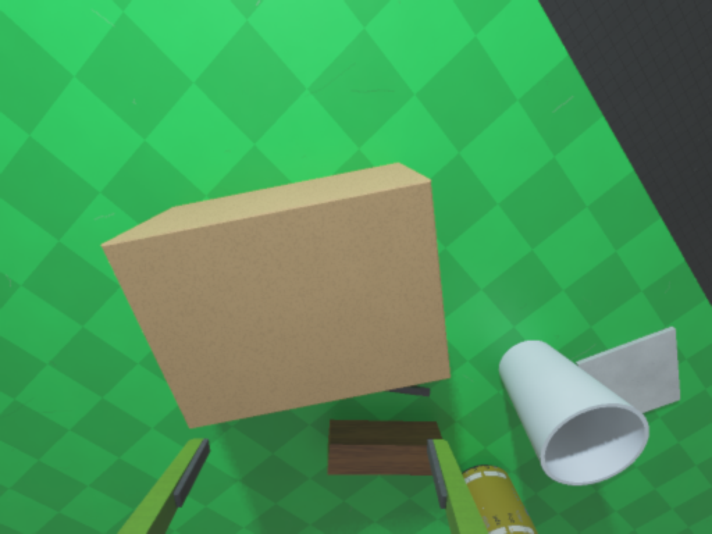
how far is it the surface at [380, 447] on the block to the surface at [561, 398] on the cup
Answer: roughly 162 mm
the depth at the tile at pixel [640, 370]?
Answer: roughly 350 mm
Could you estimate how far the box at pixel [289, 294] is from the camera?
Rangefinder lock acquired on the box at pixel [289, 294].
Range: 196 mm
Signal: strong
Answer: 196 mm
